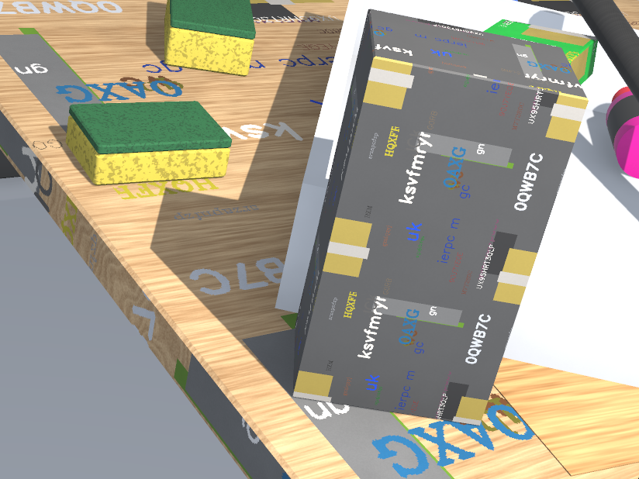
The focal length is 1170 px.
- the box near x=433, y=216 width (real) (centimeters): 10.2
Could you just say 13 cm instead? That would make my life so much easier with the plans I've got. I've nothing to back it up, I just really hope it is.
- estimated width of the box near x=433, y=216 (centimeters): 10.2
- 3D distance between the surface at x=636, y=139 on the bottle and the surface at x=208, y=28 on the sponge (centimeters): 32
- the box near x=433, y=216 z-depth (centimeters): 50.4
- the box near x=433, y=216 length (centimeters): 18.2
